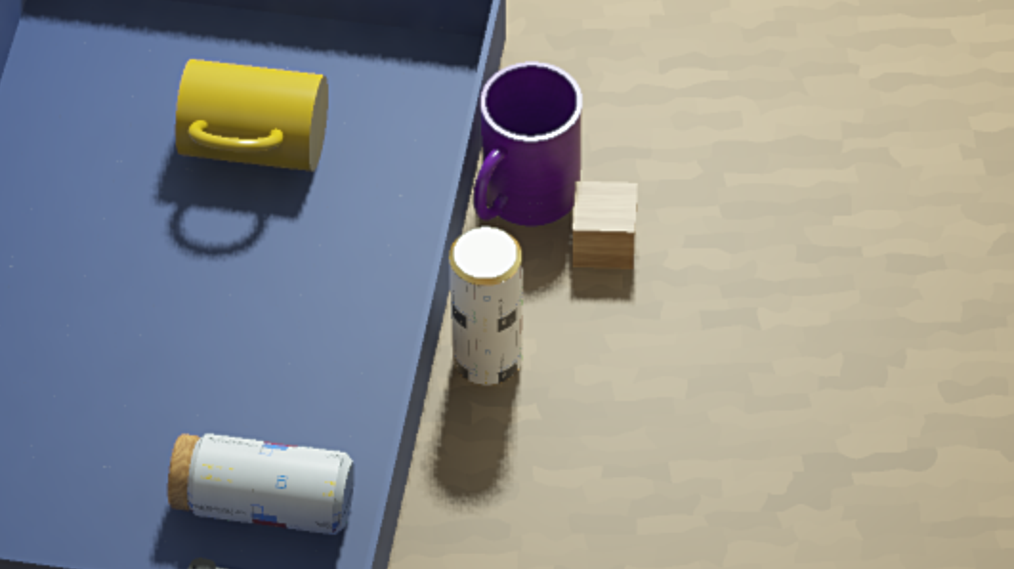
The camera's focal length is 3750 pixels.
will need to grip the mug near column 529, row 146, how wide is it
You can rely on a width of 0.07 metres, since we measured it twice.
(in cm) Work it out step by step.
Actual size: about 7.0 cm (your figure)
So the width is 7.0 cm.
